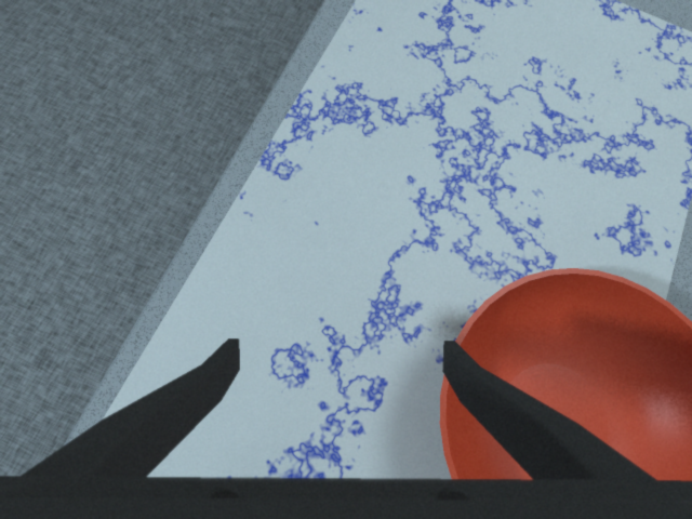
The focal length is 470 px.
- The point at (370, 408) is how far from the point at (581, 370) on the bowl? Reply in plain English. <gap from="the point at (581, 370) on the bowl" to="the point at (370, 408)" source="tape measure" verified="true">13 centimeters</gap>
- Straight line: 13 centimeters.
